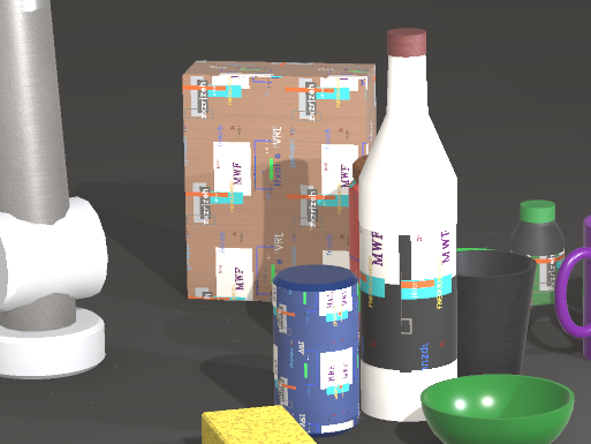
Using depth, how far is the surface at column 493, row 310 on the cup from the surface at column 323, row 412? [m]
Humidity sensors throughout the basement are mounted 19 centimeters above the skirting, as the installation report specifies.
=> 0.19 m.
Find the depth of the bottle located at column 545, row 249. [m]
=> 2.91 m.
